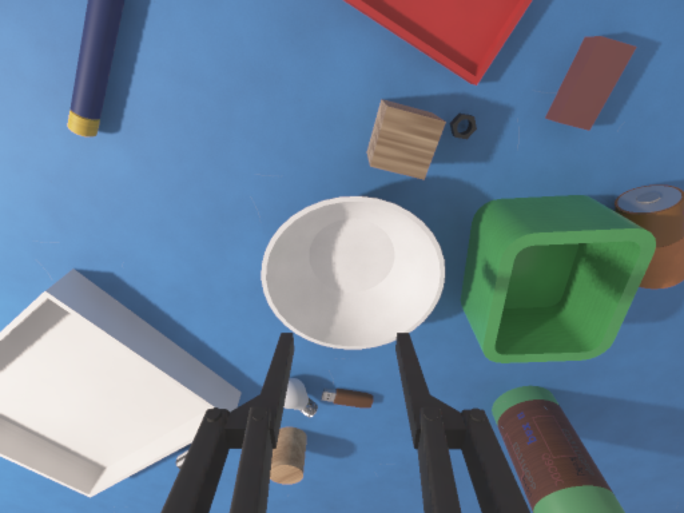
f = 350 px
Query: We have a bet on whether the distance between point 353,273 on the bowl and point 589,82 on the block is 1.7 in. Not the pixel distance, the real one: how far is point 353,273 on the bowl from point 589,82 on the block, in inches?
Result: 7
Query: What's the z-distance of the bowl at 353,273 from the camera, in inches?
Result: 10.2
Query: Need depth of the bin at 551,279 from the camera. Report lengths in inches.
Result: 10.3
